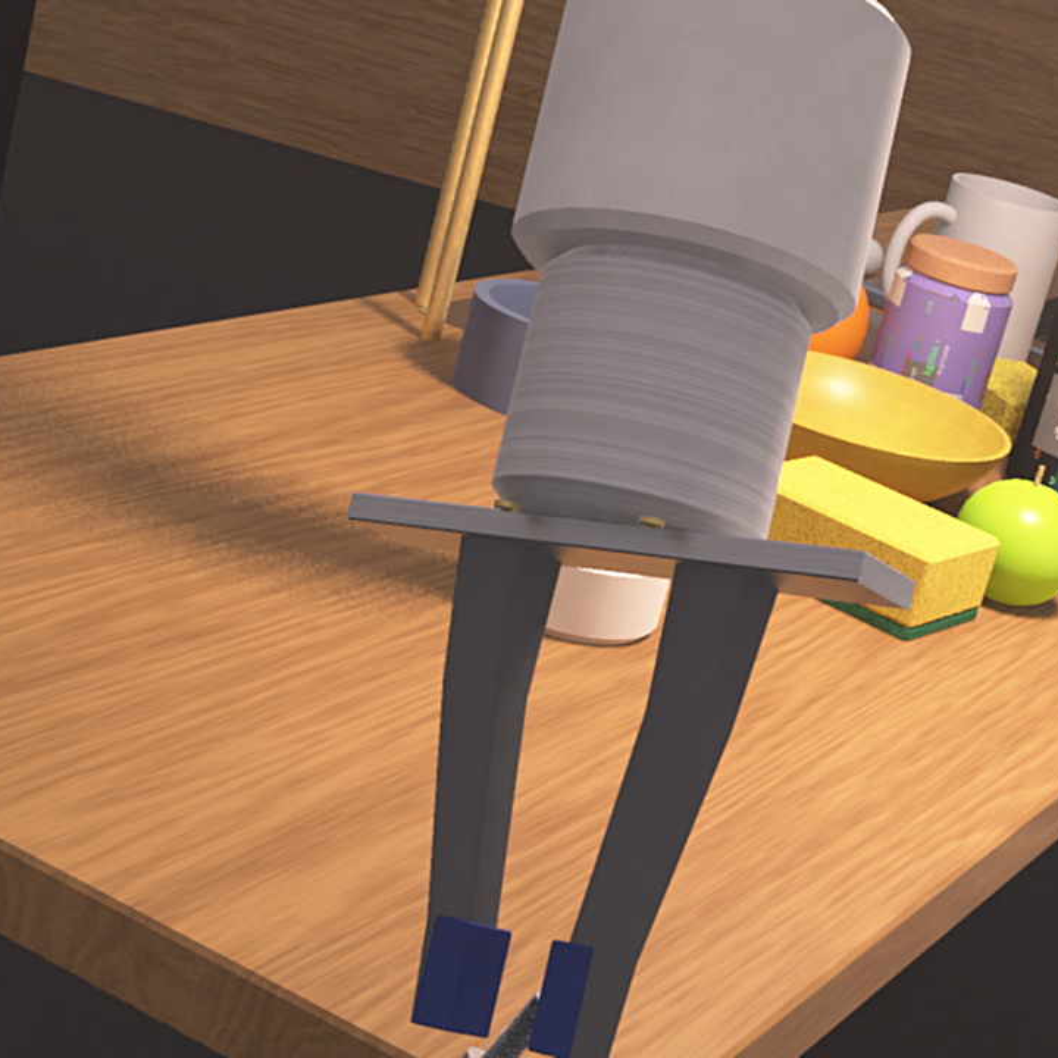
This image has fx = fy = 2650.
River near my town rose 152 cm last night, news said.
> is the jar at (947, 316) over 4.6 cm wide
Yes.
